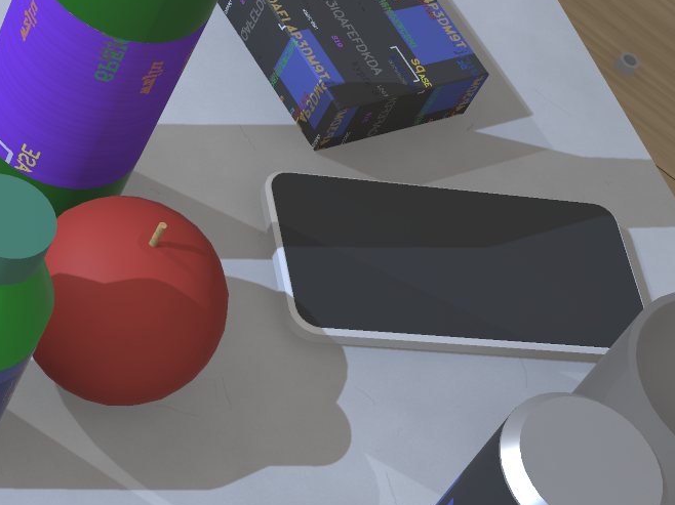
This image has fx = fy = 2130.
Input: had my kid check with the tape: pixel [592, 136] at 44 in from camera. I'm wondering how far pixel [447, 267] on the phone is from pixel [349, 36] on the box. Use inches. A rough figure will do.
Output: I get 5 in.
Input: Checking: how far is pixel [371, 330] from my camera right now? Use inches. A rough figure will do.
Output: 38 in from the camera.
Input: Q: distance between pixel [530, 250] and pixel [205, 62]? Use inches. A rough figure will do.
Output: It comes to 7 in.
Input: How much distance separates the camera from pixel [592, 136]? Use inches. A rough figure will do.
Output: The answer is 44 in.
